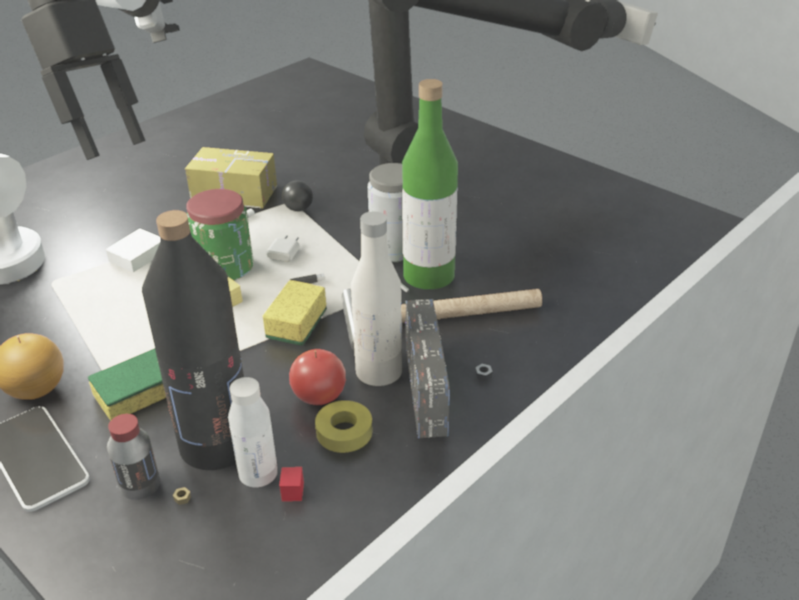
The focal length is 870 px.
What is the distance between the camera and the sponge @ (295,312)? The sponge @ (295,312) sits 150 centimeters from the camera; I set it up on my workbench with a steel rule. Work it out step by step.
Depth = 150.0 cm (as stated)
No estimate is needed, so the answer is 150.0 cm.
